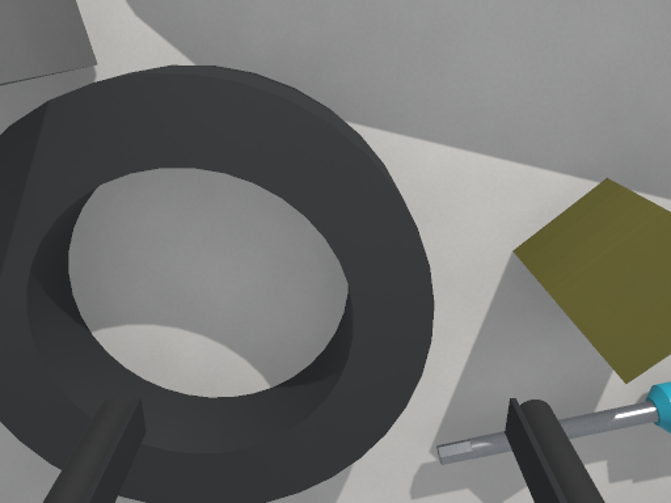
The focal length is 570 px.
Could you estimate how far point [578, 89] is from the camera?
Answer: around 14 cm
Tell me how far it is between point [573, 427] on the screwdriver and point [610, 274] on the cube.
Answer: around 6.3 cm
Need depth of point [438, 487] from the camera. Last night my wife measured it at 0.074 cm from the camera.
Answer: That 0.074 cm doesn't fit this picture. I'd estimate 18.7 cm.
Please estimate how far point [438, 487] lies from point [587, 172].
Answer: around 11 cm
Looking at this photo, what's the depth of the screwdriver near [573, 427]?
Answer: around 16.7 cm
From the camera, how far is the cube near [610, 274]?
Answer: around 12.6 cm
